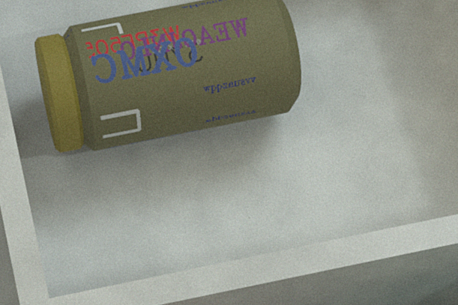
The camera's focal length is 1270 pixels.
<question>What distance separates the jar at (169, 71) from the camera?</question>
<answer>About 65.6 cm.</answer>
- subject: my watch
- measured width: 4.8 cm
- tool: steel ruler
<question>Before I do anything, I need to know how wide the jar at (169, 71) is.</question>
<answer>About 6.7 cm.</answer>
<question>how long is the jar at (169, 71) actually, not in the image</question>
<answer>About 13.5 cm.</answer>
